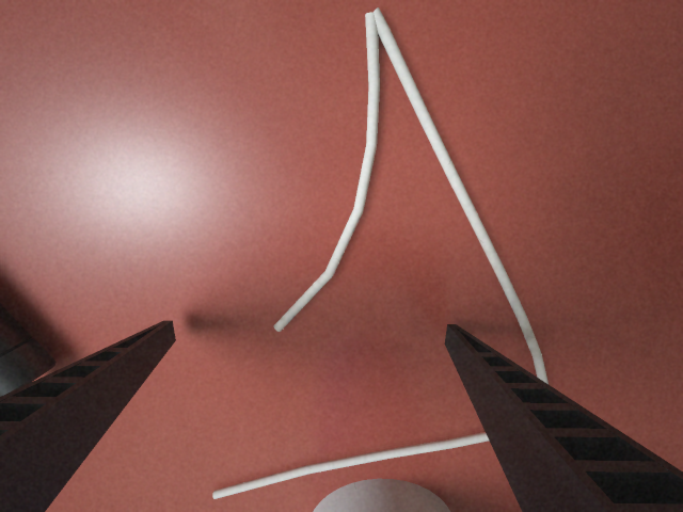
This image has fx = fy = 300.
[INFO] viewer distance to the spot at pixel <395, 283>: 103mm
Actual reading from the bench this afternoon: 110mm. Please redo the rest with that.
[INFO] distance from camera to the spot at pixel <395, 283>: 110mm
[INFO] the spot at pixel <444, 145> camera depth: 95mm
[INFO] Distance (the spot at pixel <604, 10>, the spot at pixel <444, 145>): 56mm
